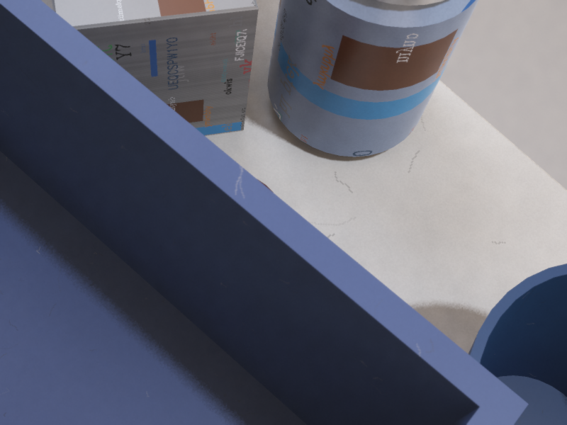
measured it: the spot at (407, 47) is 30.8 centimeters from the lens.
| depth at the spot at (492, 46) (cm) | 148.6 |
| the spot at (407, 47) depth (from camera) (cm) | 30.8 |
